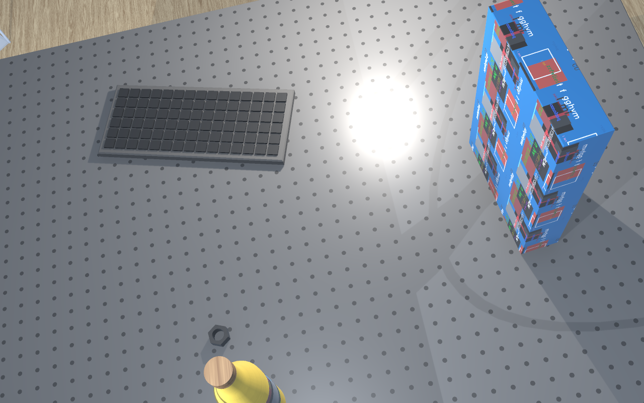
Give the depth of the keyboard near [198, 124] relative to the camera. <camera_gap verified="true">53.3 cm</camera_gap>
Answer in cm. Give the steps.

Distance ≈ 53.3 cm (from the question)
No estimate is needed, so the answer is 53.3 cm.
